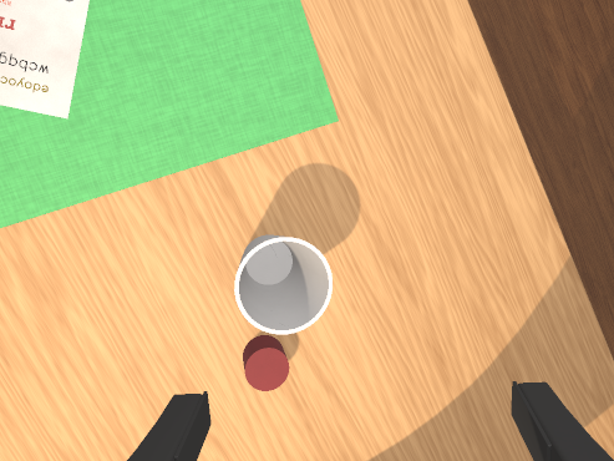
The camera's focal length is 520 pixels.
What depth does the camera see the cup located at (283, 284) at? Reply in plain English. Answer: The depth of the cup located at (283, 284) is 46.6 centimeters.
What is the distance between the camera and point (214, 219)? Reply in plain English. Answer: Point (214, 219) sits 46.6 centimeters from the camera.
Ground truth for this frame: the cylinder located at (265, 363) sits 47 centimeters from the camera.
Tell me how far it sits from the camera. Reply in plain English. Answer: The cylinder located at (265, 363) is at a depth of 47 centimeters.
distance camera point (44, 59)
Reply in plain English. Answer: Relative to the camera, point (44, 59) sits at a depth of 45 centimeters.
